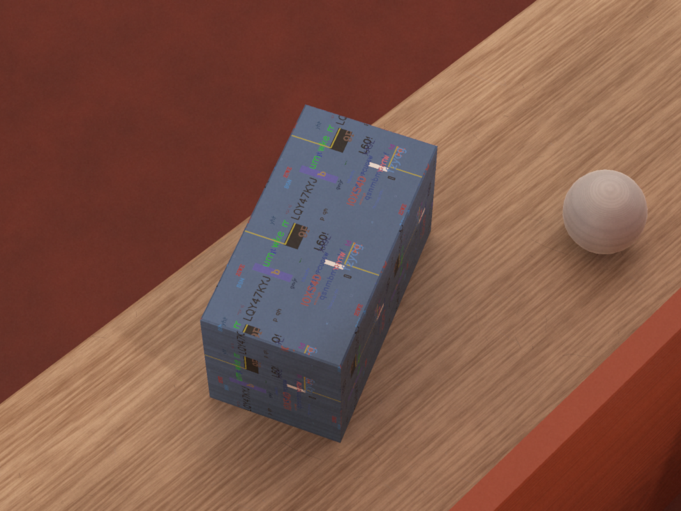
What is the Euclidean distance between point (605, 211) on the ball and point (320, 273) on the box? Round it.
6 in.
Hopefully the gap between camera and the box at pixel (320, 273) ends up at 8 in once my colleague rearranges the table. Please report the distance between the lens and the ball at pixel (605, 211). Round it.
34 in.
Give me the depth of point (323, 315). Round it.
31 in.
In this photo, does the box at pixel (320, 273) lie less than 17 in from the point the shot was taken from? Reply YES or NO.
NO.
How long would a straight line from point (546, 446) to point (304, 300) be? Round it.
9 in.
